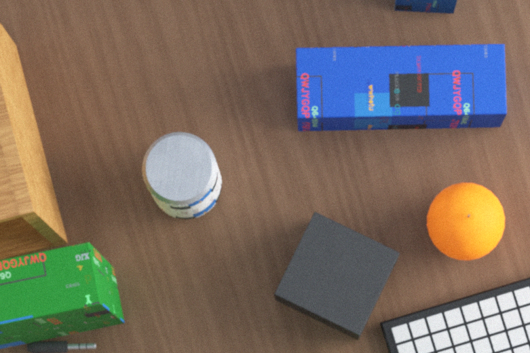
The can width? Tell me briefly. Approximately 0.07 meters.
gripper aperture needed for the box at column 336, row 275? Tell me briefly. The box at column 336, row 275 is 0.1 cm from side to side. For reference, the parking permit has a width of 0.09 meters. I think there's been a mix-up: it looks like 0.1 meters, not 0.1 cm.
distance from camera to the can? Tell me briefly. Maybe 1.92 meters.
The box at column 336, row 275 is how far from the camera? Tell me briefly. The camera is 1.96 meters from the box at column 336, row 275.
